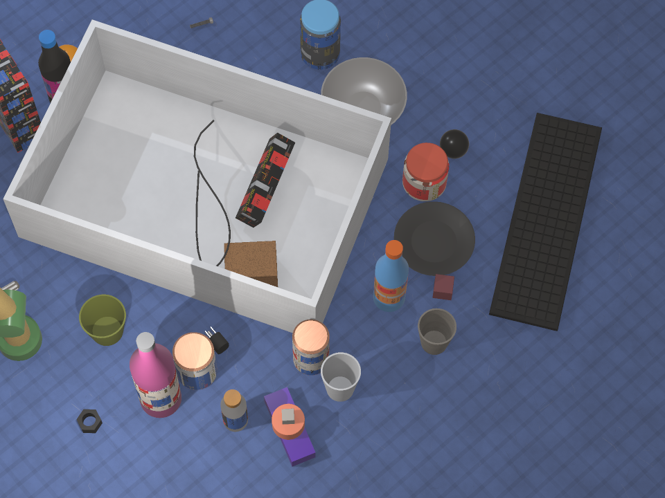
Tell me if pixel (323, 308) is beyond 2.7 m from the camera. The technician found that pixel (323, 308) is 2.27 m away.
no
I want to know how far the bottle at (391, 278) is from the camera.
~2.22 m
